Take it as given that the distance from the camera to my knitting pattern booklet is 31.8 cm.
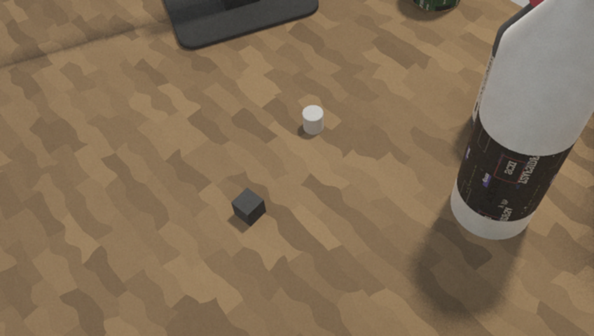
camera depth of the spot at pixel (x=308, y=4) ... 82.3 cm
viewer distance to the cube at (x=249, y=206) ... 60.7 cm
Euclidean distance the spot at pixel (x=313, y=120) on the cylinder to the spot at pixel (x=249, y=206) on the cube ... 14.1 cm
